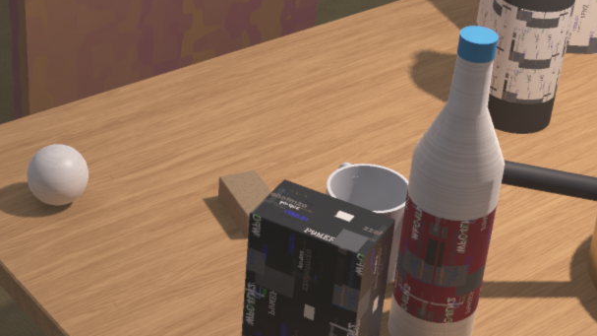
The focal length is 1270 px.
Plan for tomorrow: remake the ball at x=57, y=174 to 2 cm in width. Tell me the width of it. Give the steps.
Depth ≈ 125.5 cm
Endpoints: (27, 174), (88, 174)
Apparent span = 88 - 27 = 61 px
Real span = depth * apparent span / focal length = 125.5 * 61 / 1270 = 6.0 cm
